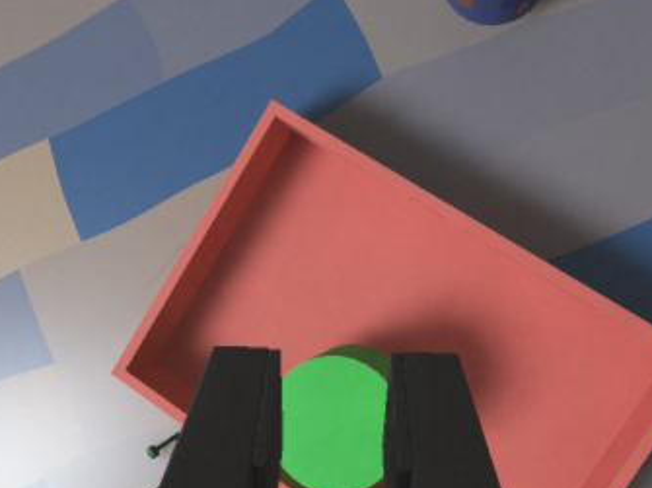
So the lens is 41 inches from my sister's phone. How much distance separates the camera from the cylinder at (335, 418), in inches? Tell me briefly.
Approximately 11.7 inches.

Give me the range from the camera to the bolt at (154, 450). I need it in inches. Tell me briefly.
Around 14.5 inches.

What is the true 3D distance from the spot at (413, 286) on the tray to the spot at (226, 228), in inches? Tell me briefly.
Roughly 4 inches.

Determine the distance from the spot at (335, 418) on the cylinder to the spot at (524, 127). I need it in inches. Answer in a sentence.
It comes to 6.7 inches.

